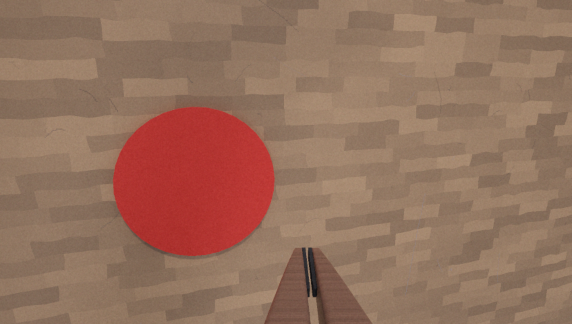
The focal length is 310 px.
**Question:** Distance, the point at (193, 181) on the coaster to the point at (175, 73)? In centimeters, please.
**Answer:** 6.5 centimetres.

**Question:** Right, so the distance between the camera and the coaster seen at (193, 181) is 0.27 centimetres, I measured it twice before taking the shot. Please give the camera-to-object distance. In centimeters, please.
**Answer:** 0.27 centimetres can't be right. It looks like about 19 centimetres.

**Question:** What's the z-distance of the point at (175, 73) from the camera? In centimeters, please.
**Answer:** 17.7 centimetres.

